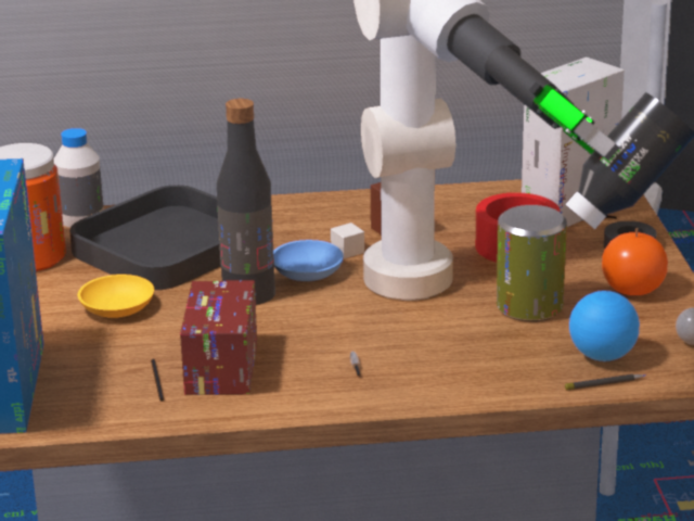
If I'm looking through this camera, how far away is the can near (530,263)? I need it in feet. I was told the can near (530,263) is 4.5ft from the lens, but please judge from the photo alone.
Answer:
6.2ft
